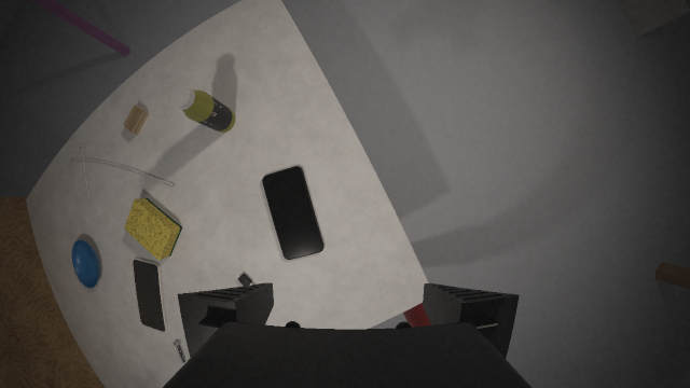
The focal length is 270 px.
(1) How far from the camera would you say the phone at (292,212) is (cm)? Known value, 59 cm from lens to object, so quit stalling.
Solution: 59 cm from the camera.
